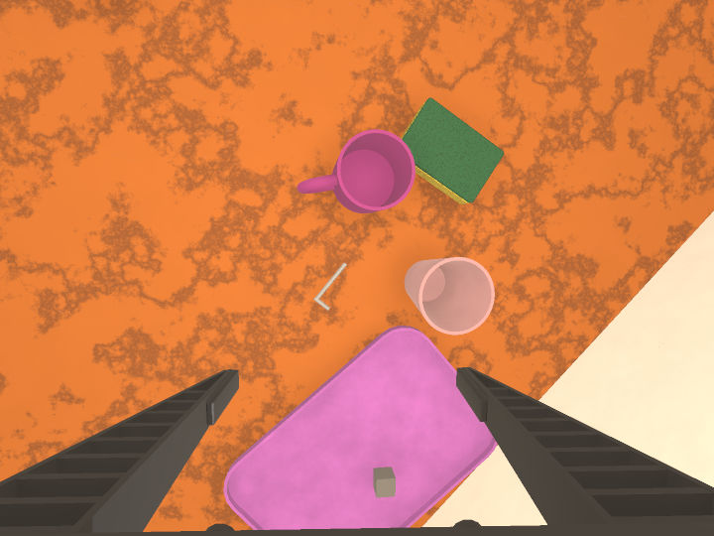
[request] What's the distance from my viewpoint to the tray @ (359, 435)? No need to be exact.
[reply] 0.45 m
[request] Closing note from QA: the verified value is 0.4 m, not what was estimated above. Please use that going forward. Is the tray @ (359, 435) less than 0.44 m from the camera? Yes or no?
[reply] Yes
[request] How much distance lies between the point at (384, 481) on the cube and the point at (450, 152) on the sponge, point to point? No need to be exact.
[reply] 0.32 m
